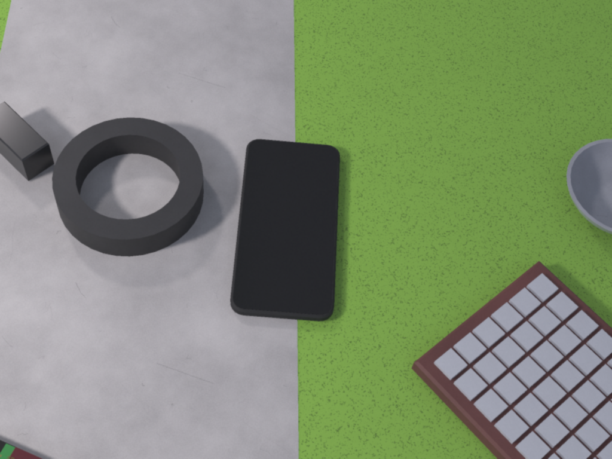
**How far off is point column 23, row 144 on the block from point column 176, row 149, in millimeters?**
About 112 mm.

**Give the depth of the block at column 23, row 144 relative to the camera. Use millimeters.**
About 683 mm.

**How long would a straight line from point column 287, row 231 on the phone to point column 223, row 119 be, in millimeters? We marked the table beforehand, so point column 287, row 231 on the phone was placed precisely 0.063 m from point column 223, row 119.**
63 mm.

